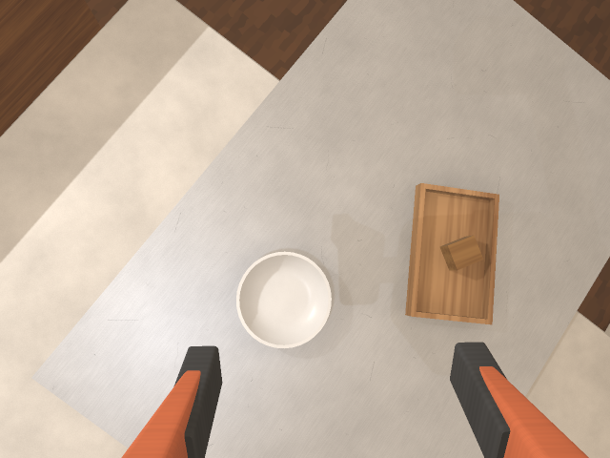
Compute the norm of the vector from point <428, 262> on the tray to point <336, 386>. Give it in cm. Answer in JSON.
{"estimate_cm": 15.6}
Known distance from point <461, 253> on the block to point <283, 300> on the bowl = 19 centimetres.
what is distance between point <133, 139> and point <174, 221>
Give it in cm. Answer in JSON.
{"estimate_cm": 9.4}
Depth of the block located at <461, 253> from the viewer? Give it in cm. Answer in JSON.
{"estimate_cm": 43.5}
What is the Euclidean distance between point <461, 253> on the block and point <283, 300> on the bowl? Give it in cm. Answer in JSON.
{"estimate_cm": 19}
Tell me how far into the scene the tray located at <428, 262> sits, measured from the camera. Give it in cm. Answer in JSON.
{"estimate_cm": 44.8}
